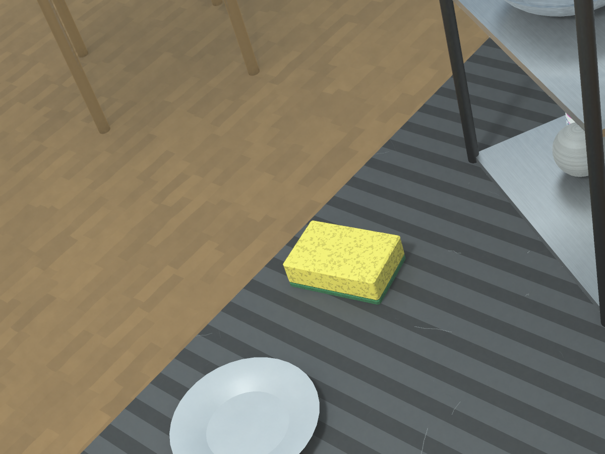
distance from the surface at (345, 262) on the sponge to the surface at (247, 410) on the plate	18.1 cm
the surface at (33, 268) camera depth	220 cm
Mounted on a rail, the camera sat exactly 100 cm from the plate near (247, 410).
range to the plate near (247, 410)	100 cm
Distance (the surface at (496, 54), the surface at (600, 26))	39.5 cm
